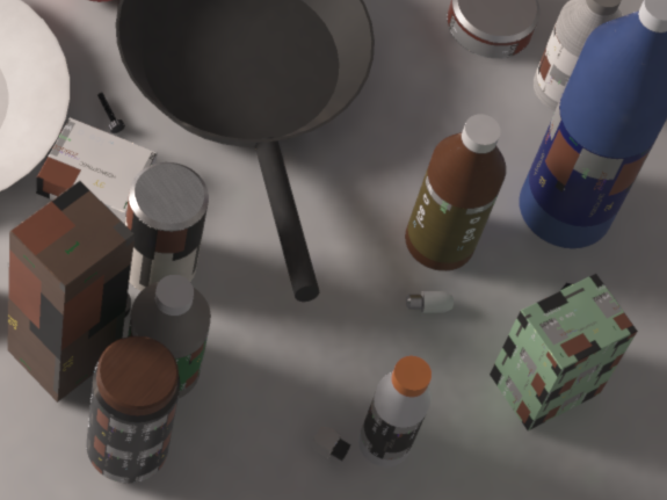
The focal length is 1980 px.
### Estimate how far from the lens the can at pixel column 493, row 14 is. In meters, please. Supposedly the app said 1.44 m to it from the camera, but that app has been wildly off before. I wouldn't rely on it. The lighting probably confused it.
1.88

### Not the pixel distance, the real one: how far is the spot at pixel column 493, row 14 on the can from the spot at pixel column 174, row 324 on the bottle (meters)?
0.5

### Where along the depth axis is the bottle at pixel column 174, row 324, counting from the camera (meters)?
1.58

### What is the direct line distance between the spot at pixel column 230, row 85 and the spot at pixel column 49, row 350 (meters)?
0.36

